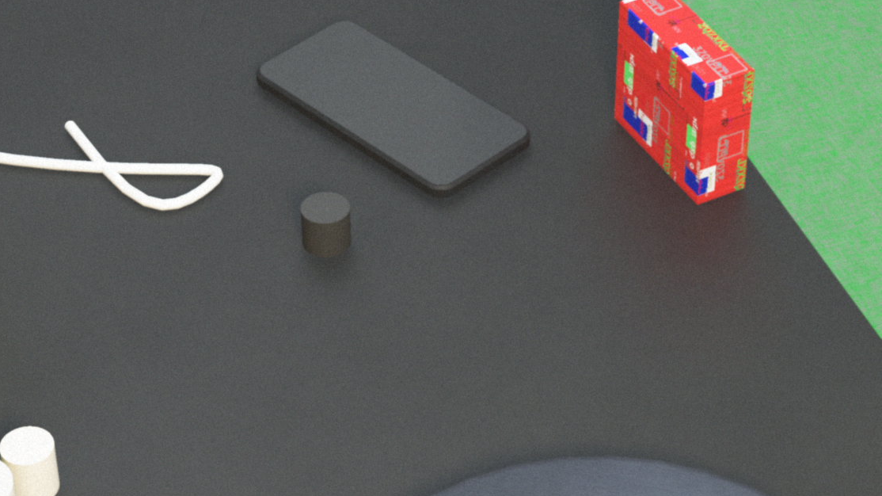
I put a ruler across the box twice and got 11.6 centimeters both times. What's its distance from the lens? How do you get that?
True size = 11.6 cm (your figure)
Opposite edges: (618, 25), (746, 158)
Size in pixels = sqrt((746 - 618)^2 + (158 - 25)^2) = 185 px
Focal length: about 2680 px
Depth = focal length * true size / size in pixels = 2680 * 11.6 / 185 = 168.0 cm
